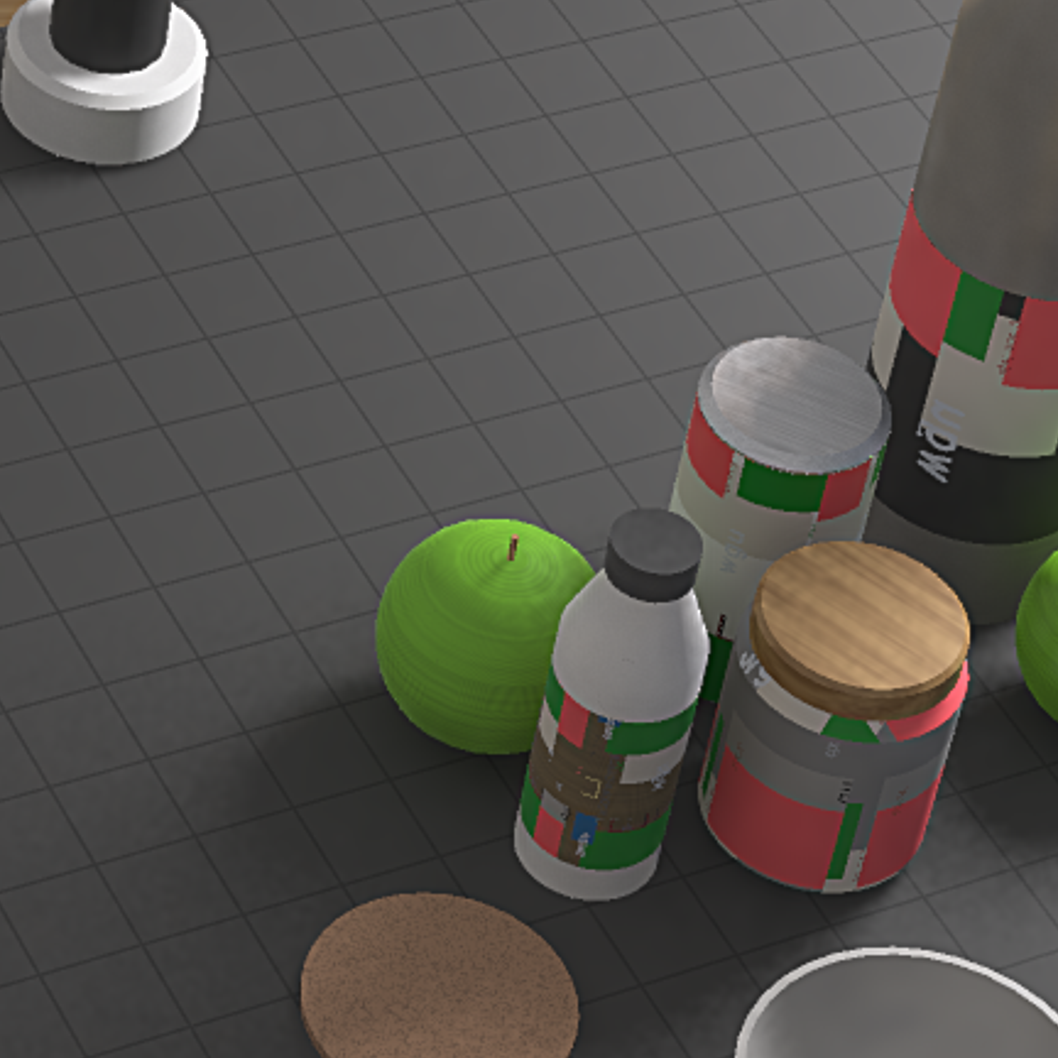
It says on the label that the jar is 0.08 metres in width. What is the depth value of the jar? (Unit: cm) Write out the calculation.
True span: about 8.0 cm (your figure)
Edge pixels: (722, 688), (948, 744)
Span in pixels = sqrt((948 - 722)^2 + (744 - 688)^2) = 233 px
Focal length: about 5190 px
Distance from the camera = focal length * true span / span in pixels = 5190 * 8.0 / 233 = 178.2 cm
